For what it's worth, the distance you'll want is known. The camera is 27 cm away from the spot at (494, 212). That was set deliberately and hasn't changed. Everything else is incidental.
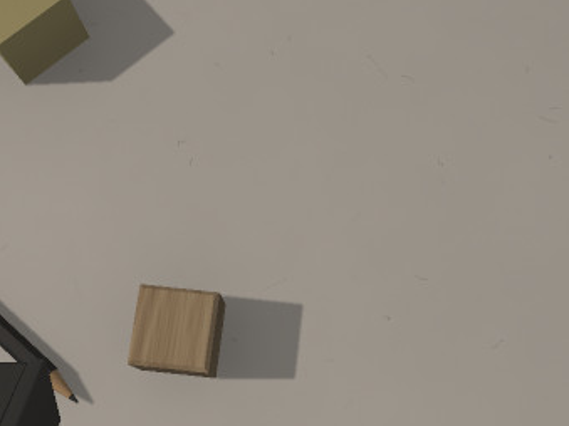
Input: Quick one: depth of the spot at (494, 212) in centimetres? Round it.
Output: 27 cm
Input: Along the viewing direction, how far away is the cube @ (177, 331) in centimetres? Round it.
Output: 24 cm
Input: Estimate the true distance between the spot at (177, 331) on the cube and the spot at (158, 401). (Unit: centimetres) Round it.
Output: 3 cm
